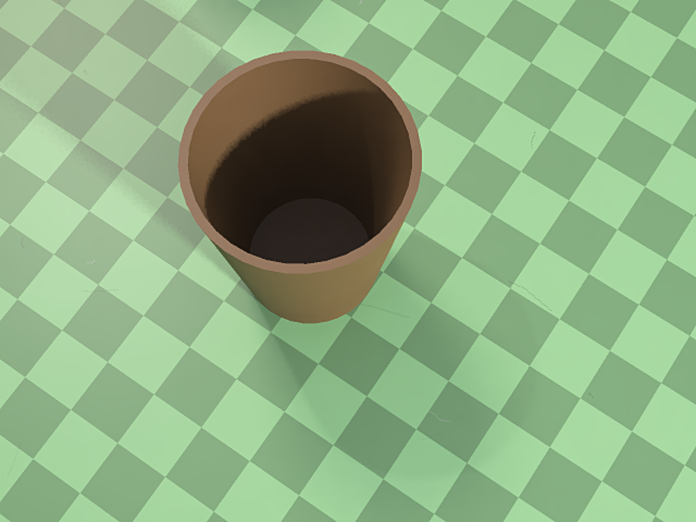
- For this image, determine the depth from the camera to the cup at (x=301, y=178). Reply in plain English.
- Approximately 0.421 m.
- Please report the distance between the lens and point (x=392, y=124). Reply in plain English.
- Close to 0.358 m.
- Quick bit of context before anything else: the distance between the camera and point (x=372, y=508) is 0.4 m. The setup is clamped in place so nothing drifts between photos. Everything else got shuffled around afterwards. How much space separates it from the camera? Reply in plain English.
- It's 0.4 m.
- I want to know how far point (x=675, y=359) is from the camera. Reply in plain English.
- That's 0.417 m.
